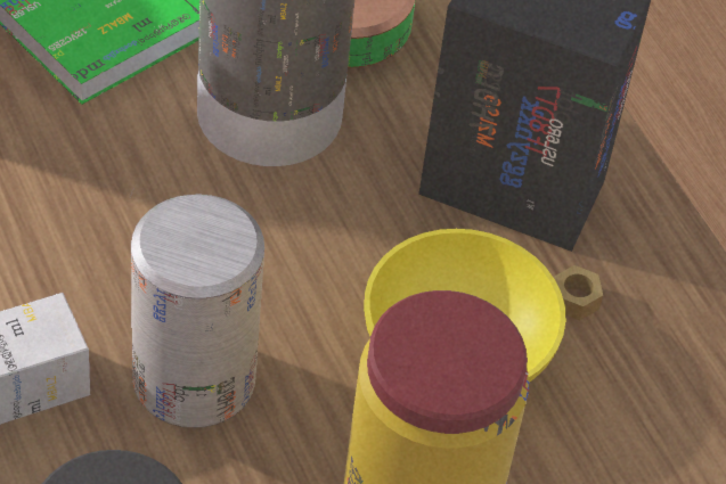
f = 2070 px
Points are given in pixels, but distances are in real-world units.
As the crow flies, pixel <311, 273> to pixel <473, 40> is 16.9 cm.
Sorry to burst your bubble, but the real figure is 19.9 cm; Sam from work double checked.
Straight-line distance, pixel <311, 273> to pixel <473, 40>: 19.9 cm.
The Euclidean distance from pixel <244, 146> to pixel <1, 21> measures 21.7 cm.
